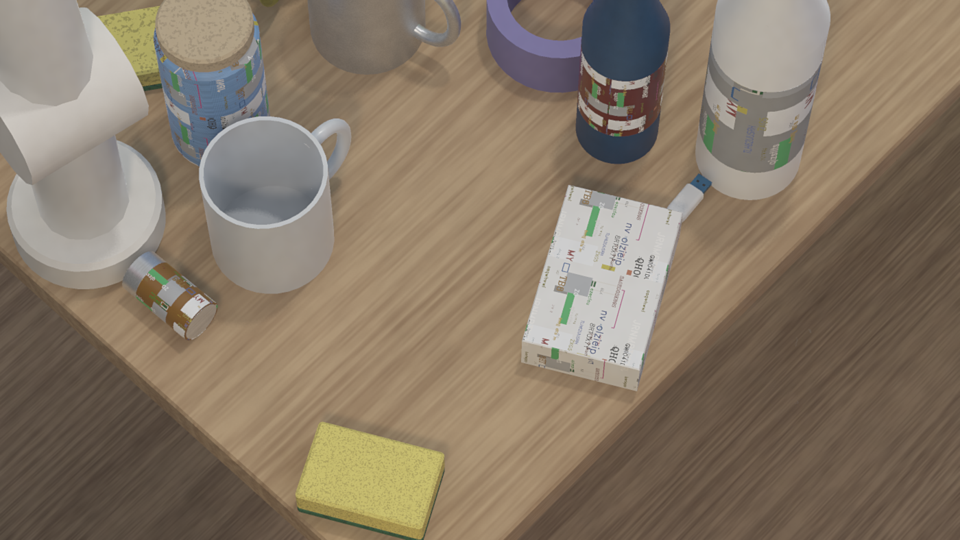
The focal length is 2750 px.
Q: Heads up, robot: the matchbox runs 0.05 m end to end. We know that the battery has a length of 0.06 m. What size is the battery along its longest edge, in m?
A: 0.06 m
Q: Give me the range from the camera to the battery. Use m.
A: about 1.67 m
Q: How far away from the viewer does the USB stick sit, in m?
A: about 1.73 m
